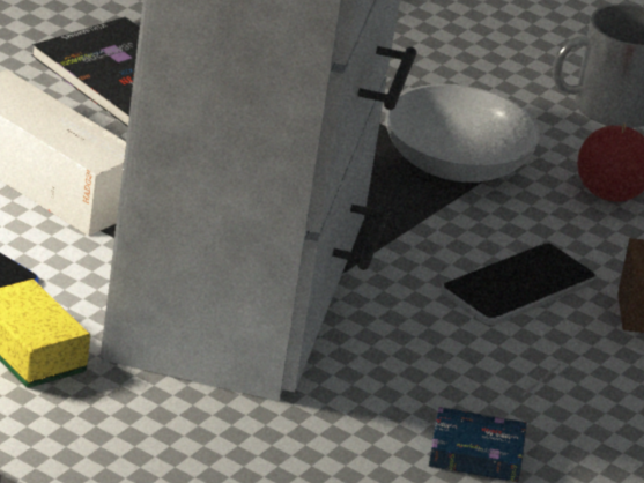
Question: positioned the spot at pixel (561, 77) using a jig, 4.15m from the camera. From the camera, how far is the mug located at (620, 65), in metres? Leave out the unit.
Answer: 4.12

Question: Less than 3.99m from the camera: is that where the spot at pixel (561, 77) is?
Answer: no

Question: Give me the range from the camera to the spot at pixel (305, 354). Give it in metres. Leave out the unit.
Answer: 3.63

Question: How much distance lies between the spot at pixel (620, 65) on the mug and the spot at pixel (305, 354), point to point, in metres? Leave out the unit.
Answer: 0.68

